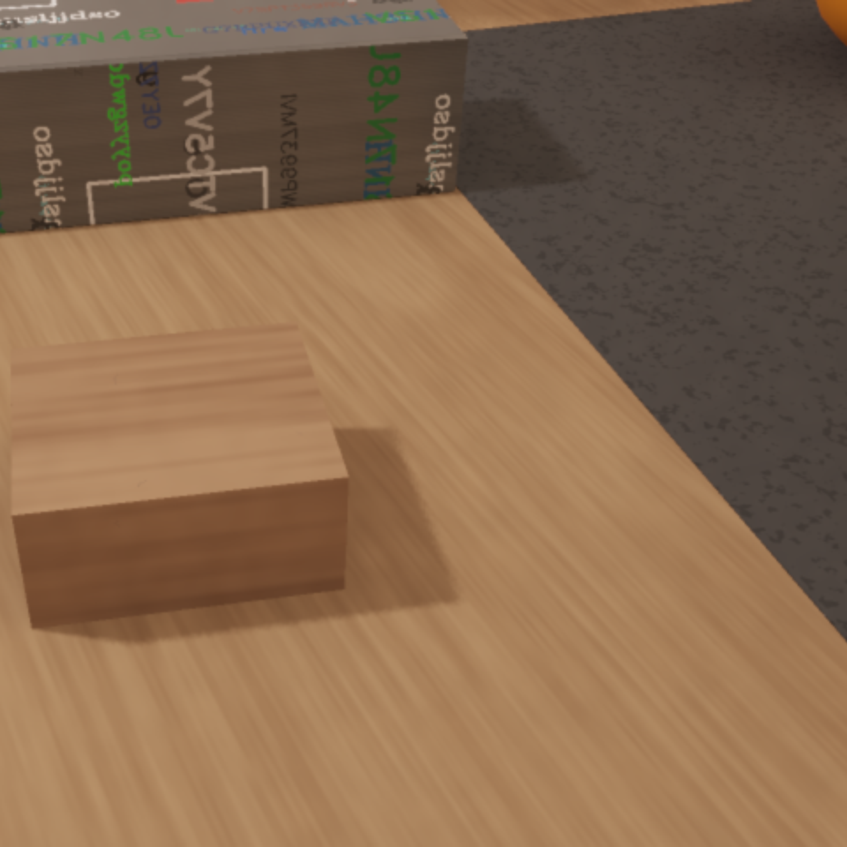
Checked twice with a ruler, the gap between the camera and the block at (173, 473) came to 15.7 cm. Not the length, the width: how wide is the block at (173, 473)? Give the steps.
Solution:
Depth: about 15.7 cm (from the question)
Edge pixels: (11, 490), (337, 449)
Size in pixels = sqrt((337 - 11)^2 + (490 - 449)^2) = 329 px
Focal length: about 1260 px
Actual size = depth * size in pixels / focal length = 15.7 * 329 / 1260 = 4.1 cm
